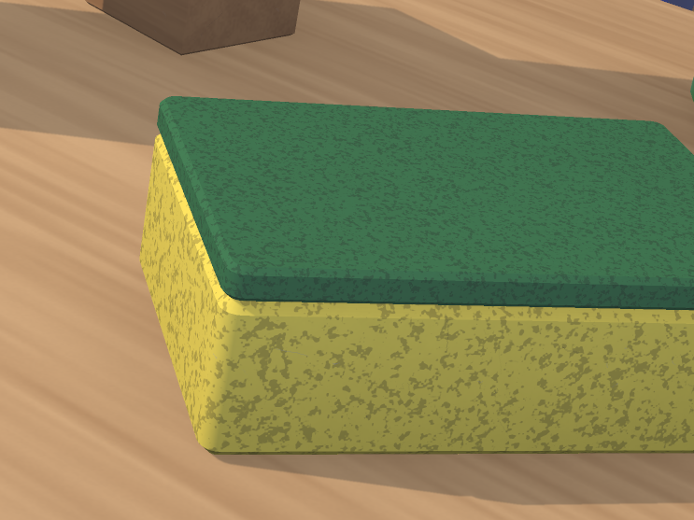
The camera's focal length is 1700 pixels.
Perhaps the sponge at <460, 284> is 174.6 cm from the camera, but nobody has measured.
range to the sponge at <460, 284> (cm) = 26.7
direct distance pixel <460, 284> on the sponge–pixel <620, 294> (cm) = 2.8
